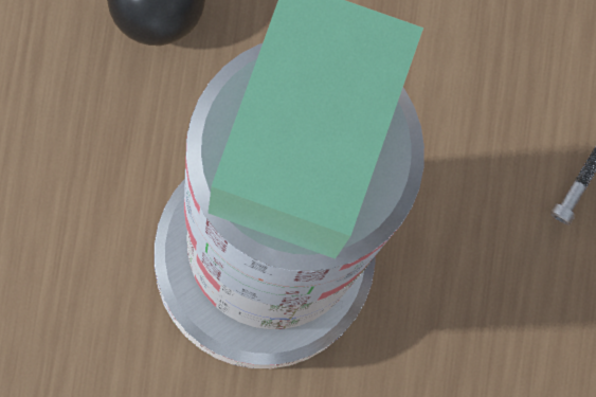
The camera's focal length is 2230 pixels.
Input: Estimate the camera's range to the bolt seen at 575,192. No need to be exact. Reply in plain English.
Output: The depth is 0.89 meters.
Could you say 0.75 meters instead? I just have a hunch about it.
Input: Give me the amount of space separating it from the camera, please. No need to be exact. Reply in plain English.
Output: 0.89 meters from the camera.
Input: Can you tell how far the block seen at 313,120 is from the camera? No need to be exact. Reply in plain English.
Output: It's about 0.56 meters away.
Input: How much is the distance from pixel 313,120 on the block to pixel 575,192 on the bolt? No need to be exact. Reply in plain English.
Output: It comes to 0.35 meters.
